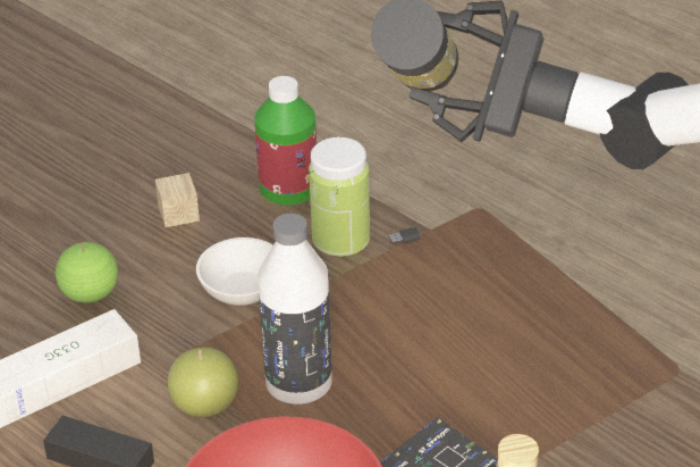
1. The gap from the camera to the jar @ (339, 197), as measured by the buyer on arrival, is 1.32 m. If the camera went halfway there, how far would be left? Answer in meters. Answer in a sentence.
It works out to 0.66 m.
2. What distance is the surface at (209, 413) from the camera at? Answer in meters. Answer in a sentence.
The camera is 1.22 m from the surface at (209, 413).
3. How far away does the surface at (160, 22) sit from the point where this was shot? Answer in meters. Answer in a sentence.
The depth is 2.8 m.
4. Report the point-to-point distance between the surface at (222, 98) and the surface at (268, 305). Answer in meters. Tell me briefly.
1.48 m
